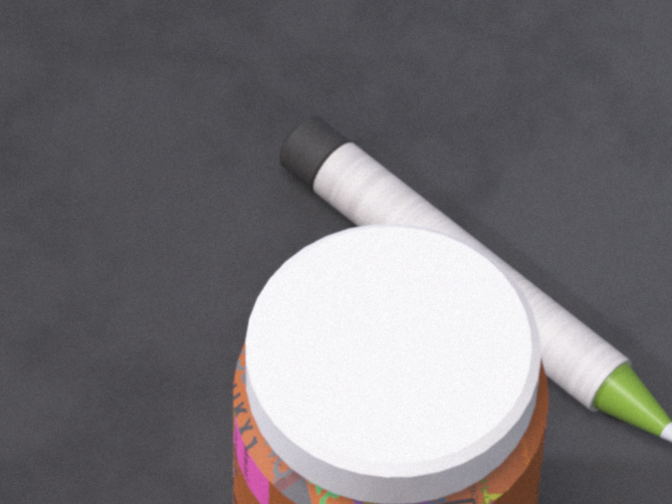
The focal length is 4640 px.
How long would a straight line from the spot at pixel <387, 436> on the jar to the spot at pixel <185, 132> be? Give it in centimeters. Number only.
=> 17.7
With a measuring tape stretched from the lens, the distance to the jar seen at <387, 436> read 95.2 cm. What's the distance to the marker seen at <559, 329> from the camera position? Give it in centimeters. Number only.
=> 107.2
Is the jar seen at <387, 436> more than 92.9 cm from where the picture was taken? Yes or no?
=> Yes.
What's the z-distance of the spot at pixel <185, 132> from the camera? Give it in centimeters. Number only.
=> 111.7
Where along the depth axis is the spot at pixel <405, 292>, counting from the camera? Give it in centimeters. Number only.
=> 97.1
